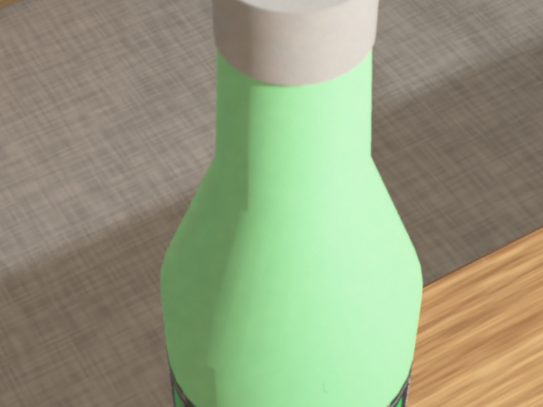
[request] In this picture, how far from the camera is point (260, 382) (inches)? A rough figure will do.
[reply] I'd estimate 11 inches.
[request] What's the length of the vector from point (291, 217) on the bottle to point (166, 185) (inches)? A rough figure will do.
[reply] Around 42 inches.
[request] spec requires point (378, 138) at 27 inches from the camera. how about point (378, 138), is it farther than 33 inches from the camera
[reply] Yep.
